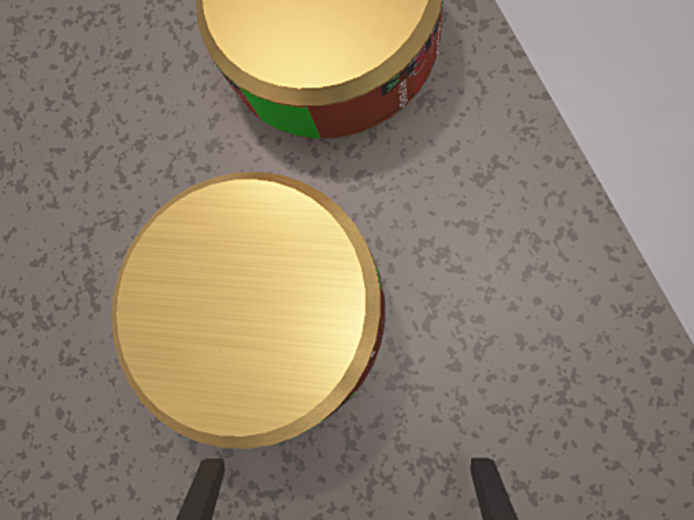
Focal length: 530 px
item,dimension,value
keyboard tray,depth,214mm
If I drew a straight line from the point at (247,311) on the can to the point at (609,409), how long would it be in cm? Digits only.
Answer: 12.1
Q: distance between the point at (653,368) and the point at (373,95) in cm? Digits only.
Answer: 12.8
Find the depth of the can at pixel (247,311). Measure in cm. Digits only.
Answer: 15.8
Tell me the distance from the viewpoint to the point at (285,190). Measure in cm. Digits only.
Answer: 16.4
